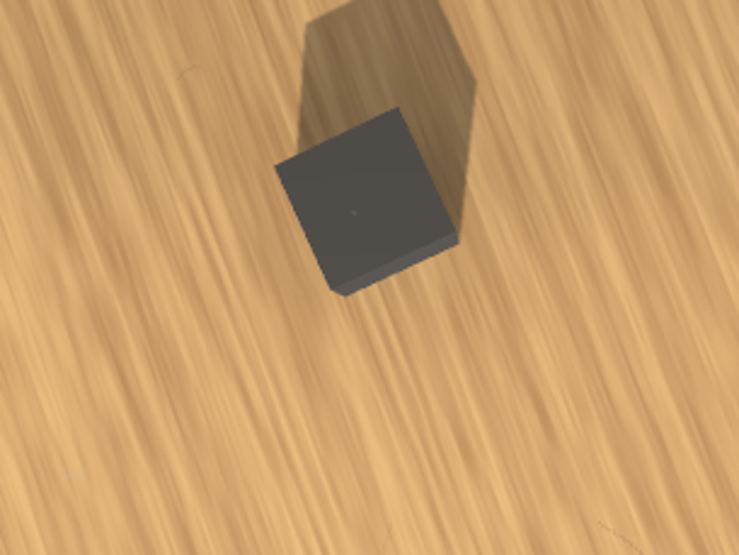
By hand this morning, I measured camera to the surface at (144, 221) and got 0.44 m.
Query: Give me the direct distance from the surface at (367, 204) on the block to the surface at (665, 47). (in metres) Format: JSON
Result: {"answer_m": 0.119}
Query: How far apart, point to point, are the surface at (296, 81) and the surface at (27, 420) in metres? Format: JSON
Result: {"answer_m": 0.151}
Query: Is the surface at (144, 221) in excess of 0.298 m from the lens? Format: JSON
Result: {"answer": true}
